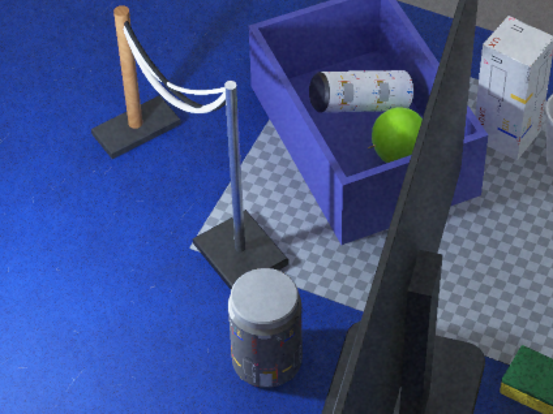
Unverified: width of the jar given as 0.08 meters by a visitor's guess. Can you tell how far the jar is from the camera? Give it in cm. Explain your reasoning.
Actual size ≈ 8.2 cm
Endpoints: (230, 328), (301, 328)
Apparent size = 301 - 230 = 71 px
Focal length ≈ 1610 px
Depth = focal length * actual size / apparent size = 1610 * 8.2 / 71 = 185.9 cm
